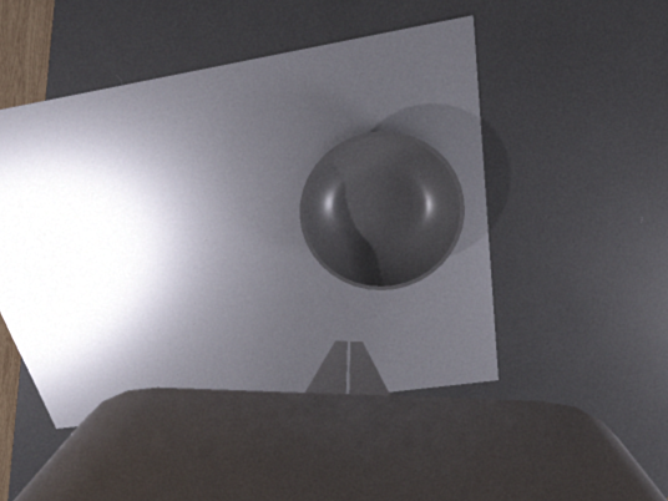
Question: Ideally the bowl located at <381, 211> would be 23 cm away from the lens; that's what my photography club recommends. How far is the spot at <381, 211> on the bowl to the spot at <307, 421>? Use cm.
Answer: 25.5

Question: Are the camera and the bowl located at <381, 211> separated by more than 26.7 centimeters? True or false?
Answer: True

